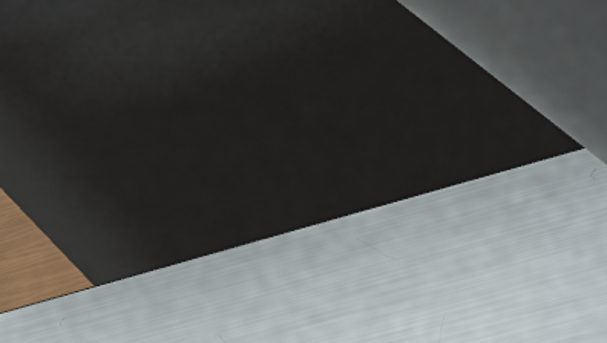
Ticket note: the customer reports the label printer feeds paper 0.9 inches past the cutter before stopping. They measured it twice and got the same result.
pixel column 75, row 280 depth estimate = 70.9 inches
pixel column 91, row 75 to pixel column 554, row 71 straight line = 29.1 inches
